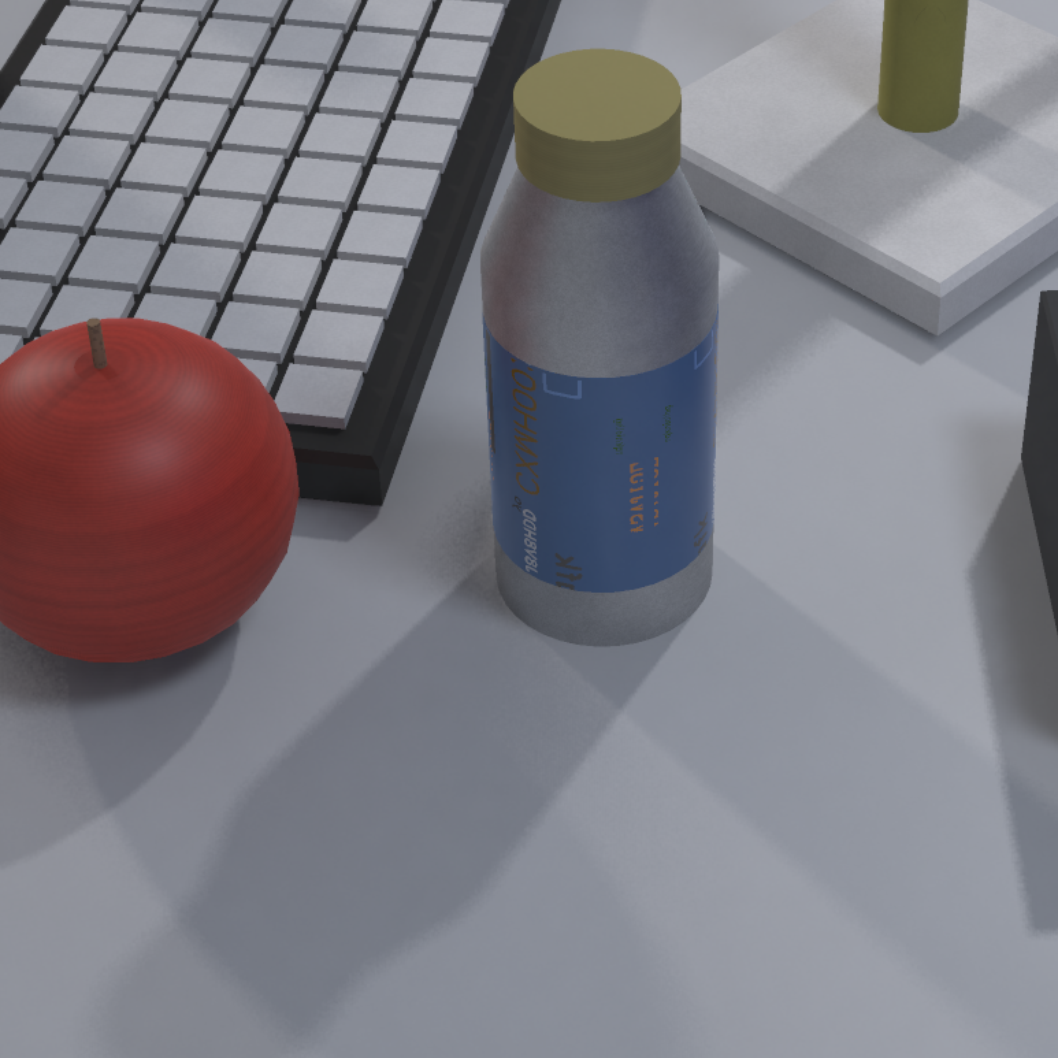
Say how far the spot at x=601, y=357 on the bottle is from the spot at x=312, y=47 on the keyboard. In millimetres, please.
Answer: about 217 millimetres
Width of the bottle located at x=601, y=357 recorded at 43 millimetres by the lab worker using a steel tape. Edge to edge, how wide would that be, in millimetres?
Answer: 43 millimetres
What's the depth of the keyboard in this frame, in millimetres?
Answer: about 664 millimetres
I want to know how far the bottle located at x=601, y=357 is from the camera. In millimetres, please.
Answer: about 480 millimetres
